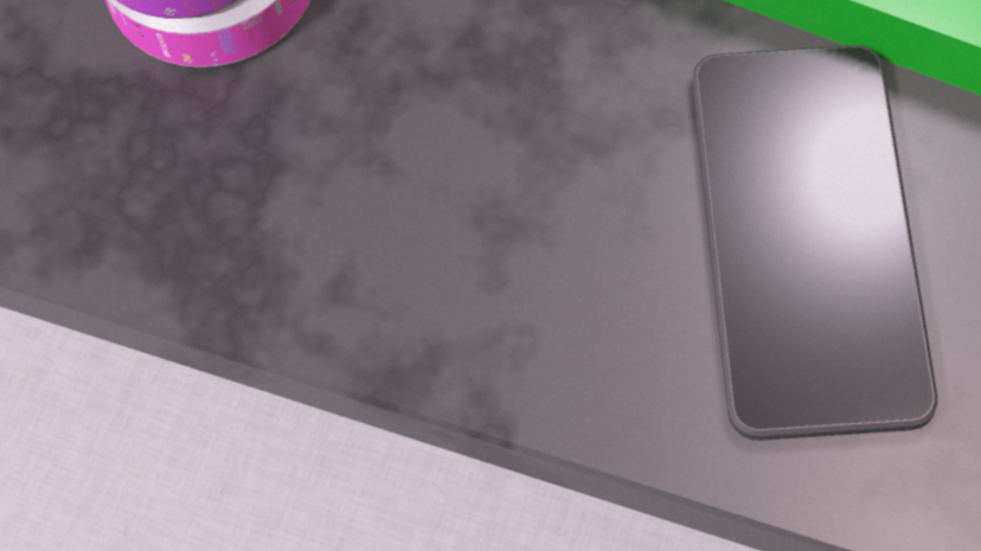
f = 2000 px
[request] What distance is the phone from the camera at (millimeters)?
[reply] 726mm
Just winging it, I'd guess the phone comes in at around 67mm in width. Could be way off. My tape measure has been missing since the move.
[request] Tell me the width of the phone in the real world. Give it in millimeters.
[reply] 74mm
